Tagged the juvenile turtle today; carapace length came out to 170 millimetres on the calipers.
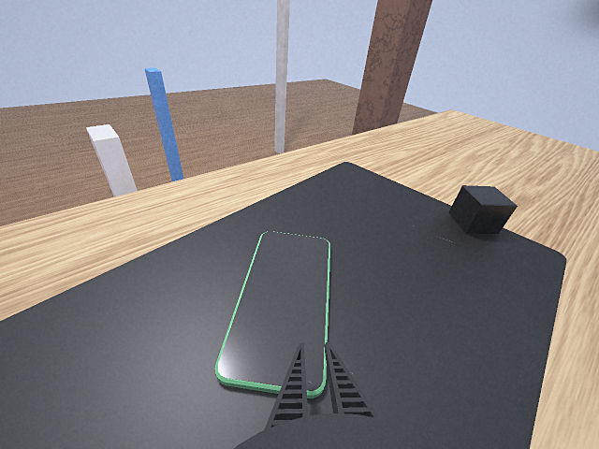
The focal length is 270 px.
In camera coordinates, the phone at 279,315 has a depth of 211 millimetres.
